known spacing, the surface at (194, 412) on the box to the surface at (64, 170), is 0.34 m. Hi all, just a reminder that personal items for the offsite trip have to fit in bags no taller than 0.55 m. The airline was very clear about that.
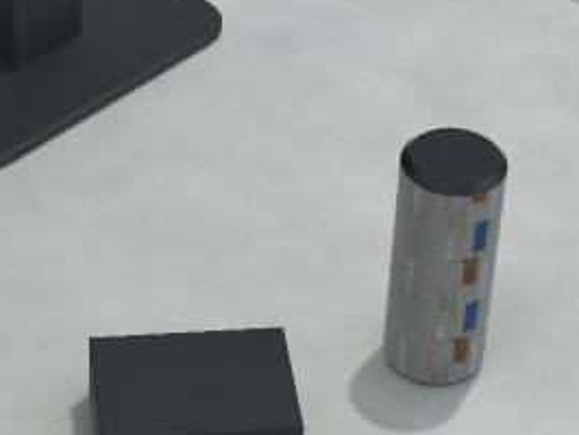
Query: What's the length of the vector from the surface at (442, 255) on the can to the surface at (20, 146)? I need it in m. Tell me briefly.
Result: Straight line: 0.4m.
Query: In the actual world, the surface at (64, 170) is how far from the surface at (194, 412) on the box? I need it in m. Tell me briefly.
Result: Based on your figure, 0.34m.
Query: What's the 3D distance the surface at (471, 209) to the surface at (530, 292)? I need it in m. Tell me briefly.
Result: Straight line: 0.2m.
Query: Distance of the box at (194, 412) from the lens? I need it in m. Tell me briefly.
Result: That's 1.66m.
